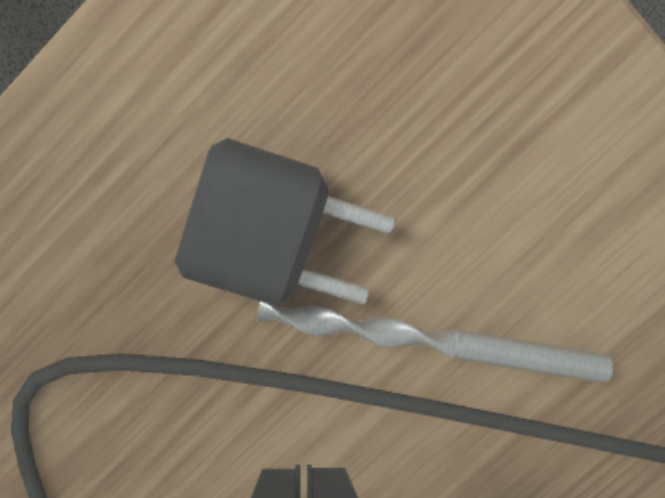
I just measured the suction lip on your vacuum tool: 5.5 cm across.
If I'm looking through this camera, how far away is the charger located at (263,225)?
16.7 cm
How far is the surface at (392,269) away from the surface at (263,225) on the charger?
4.5 cm
